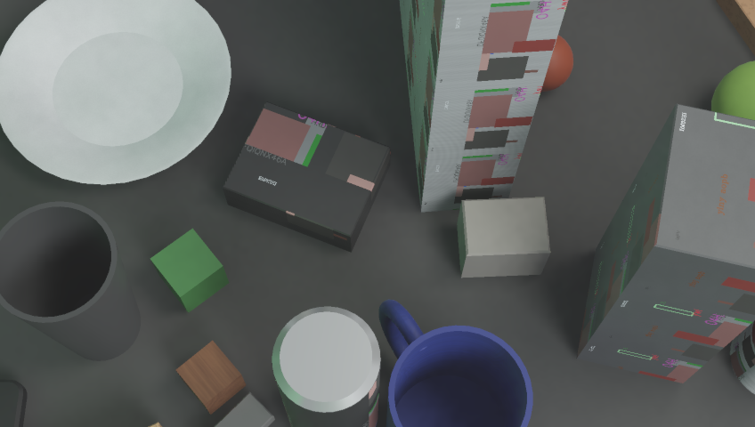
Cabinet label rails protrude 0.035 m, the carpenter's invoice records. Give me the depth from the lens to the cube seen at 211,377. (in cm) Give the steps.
True size: about 2.8 cm
Edge pixels: (192, 392), (230, 361)
Size in pixels = sqrt((230 - 192)^2 + (392 - 361)^2) = 49 px
Focal length: about 1080 px
Depth = focal length * true size / size in pixels = 1080 * 2.8 / 49 = 61.7 cm
